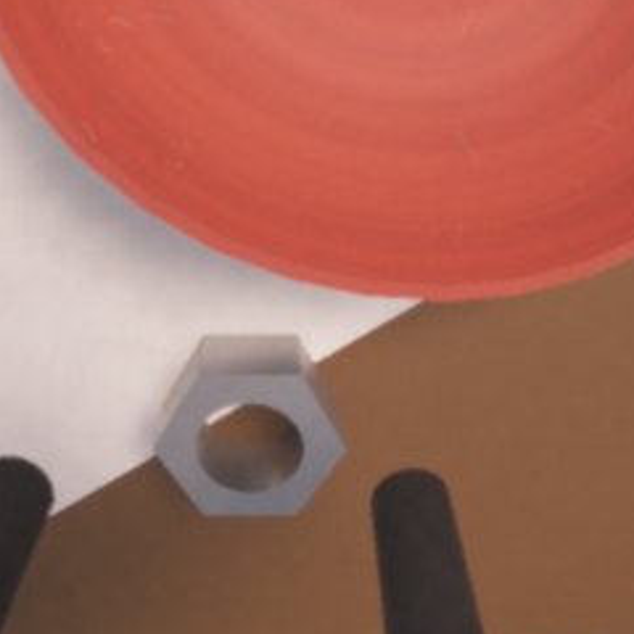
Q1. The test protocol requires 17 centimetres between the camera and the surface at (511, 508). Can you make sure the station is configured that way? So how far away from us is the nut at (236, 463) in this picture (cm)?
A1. ~17.6 centimetres

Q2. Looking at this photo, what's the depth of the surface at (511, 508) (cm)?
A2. ~20.5 centimetres

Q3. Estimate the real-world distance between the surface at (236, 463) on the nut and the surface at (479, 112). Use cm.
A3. ~10 centimetres

